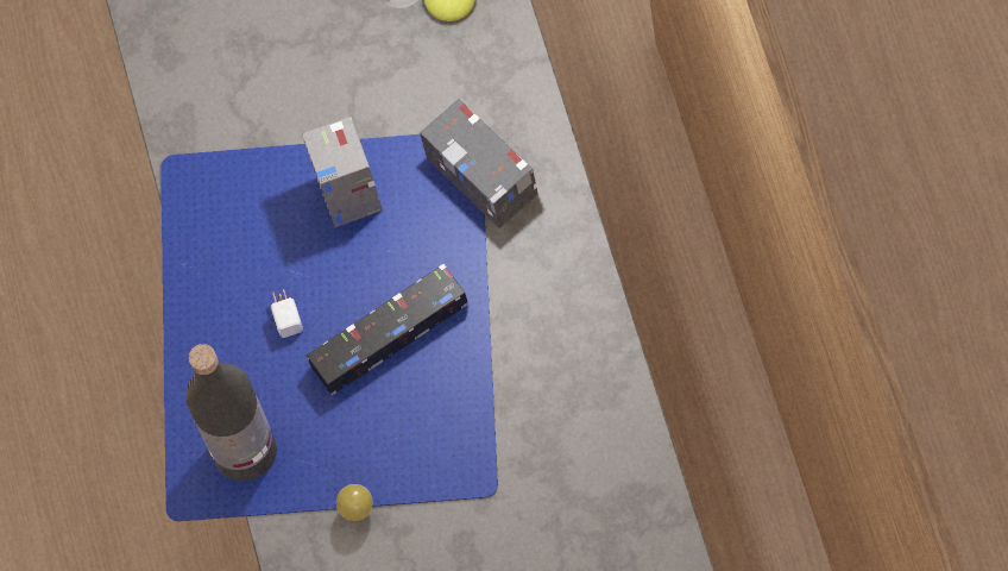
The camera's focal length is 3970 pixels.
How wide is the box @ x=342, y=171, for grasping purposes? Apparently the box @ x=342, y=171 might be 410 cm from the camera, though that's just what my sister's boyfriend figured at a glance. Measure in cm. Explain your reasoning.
Distance: about 463.8 cm
Edges: (317, 180), (367, 163)
Span in pixels = sqrt((367 - 317)^2 + (180 - 163)^2) = 53 px
Actual span = distance * span in pixels / focal length = 463.8 * 53 / 3970 = 6.2 cm
